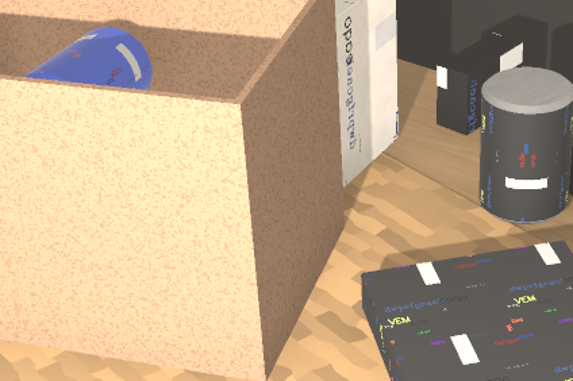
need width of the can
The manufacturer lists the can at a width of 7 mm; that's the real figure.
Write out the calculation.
7 mm can't be right, so I'll go by the picture.
Distance from the camera: about 101.9 cm
Endpoints: (480, 144), (570, 147)
Size in the image = sqrt((570 - 480)^2 + (147 - 144)^2) = 90 px
Focal length: about 1280 px
True size = distance from the camera * size in the image / focal length = 101.9 * 90 / 1280 = 7.2 cm
